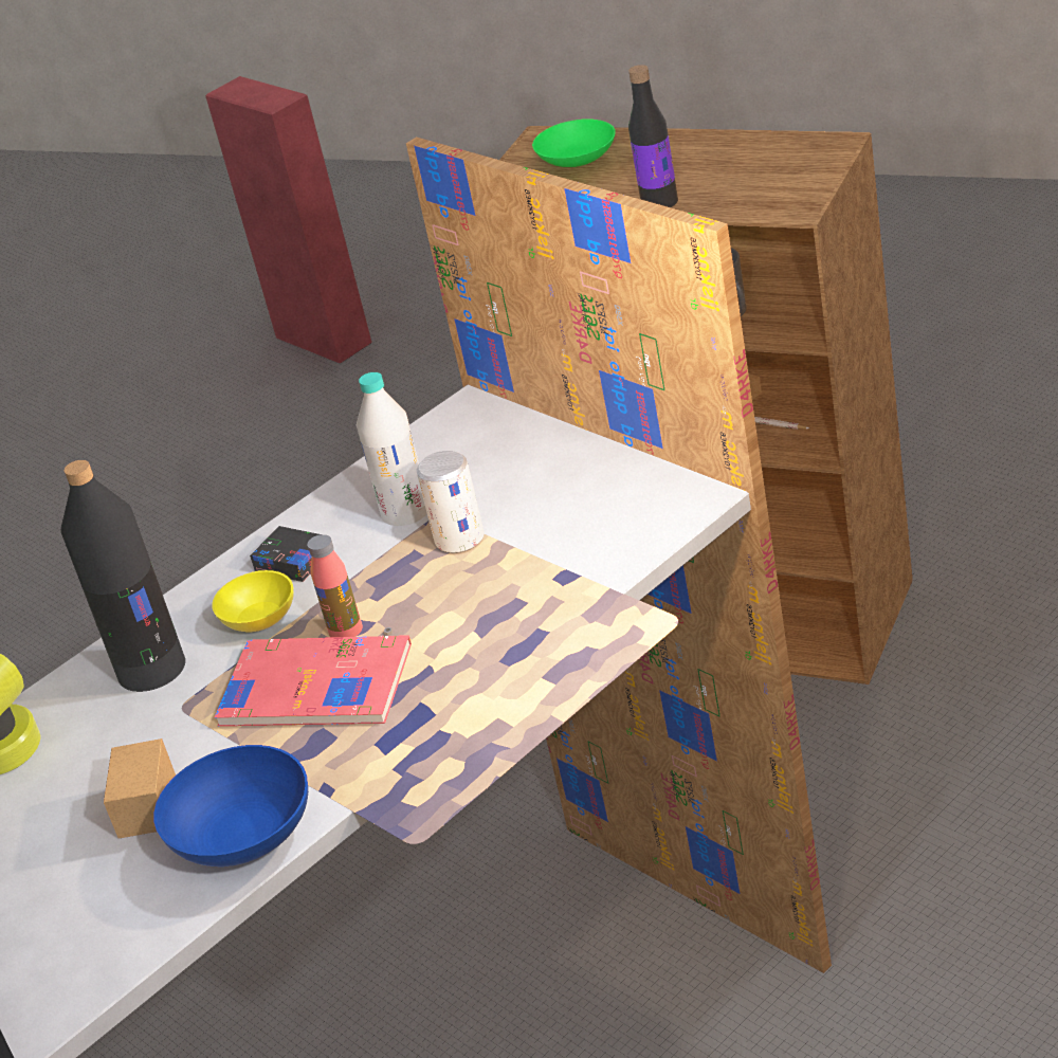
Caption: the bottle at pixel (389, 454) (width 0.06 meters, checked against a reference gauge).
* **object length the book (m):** 0.2
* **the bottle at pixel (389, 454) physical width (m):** 0.06
